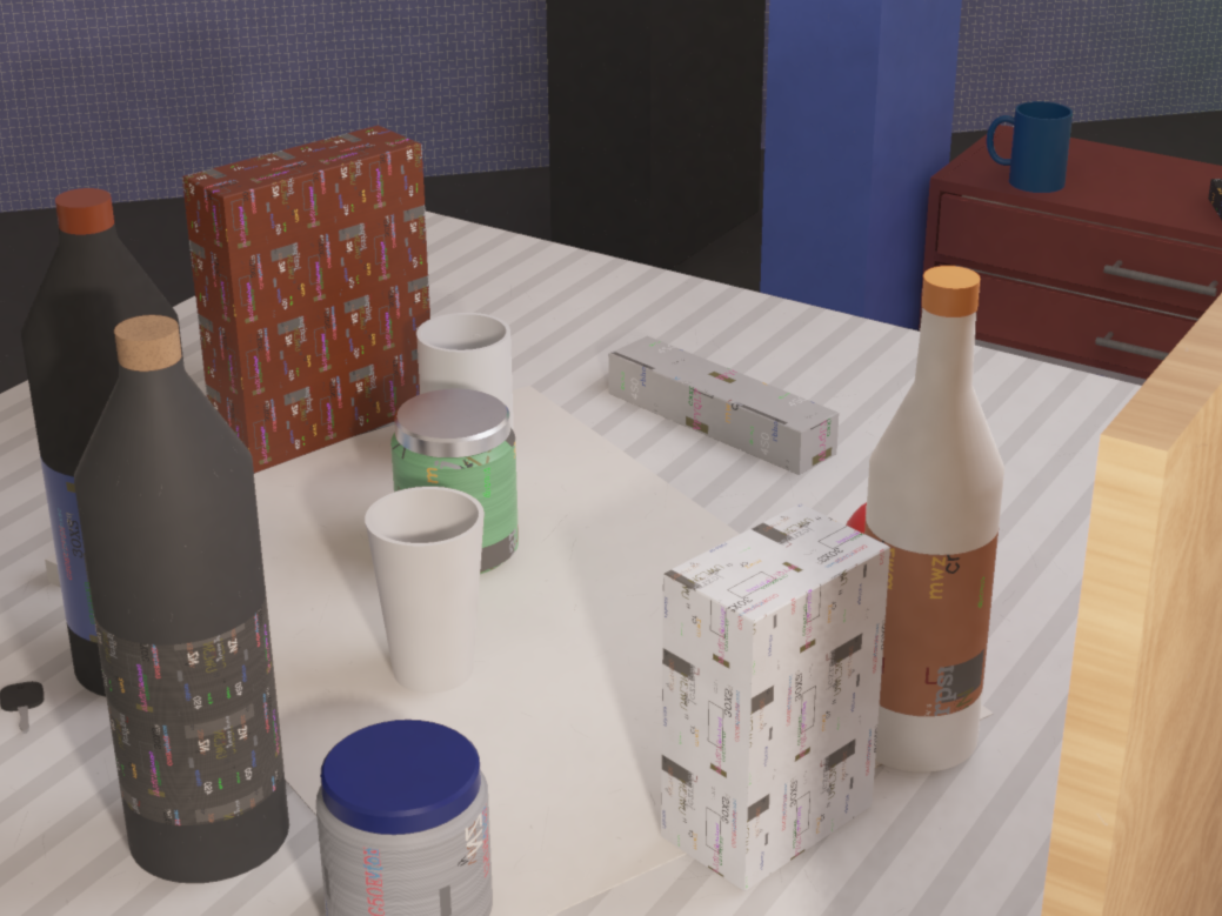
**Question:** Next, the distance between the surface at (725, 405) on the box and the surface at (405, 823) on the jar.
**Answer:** Around 60.3 centimetres.

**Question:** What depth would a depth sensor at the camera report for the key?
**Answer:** It's about 124 centimetres away.

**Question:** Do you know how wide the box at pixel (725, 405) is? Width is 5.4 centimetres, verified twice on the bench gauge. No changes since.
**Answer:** Using the given value, 5.4 centimetres.

